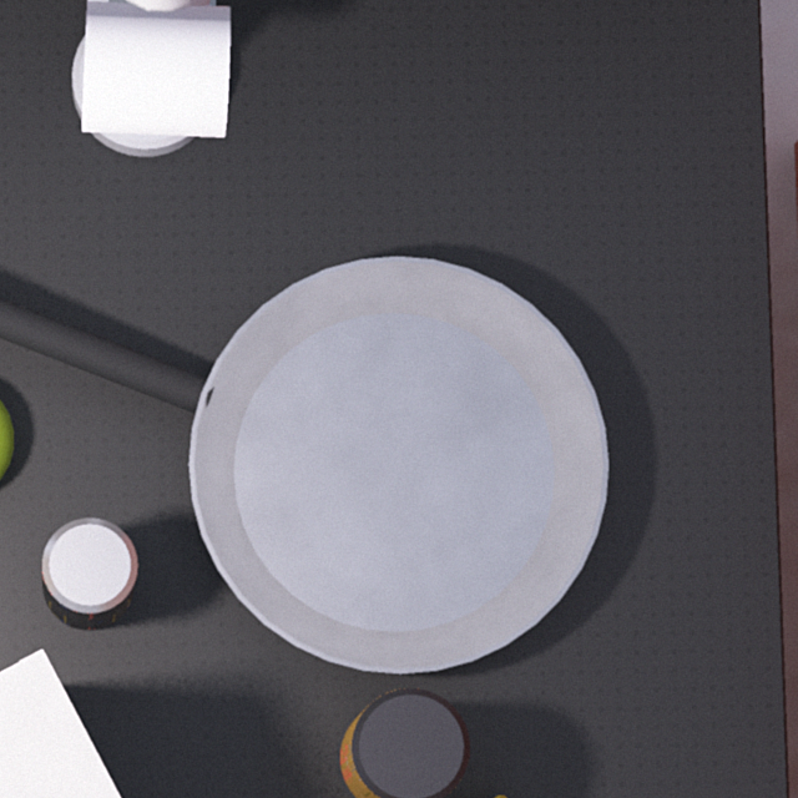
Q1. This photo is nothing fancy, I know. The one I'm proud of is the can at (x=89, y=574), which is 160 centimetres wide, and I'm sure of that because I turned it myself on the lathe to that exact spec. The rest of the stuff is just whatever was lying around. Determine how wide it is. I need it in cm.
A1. About 5 centimetres, going by the photo. Is 160 centimetres a typo?

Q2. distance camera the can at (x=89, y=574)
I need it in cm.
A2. 289 centimetres

